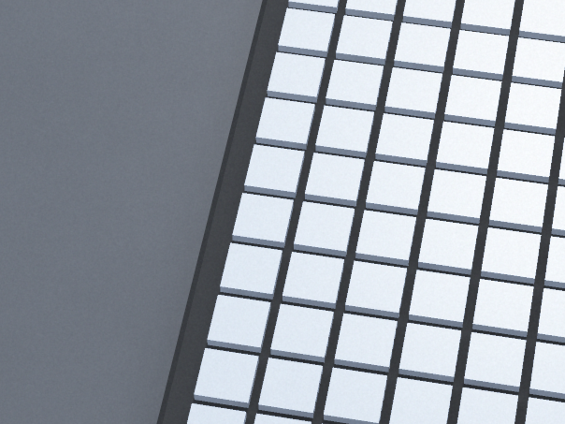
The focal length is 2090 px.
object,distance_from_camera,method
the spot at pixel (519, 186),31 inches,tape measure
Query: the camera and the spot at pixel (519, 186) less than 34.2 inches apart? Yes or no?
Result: Yes
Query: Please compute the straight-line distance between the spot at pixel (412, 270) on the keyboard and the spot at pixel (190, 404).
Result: Straight line: 3.9 inches.
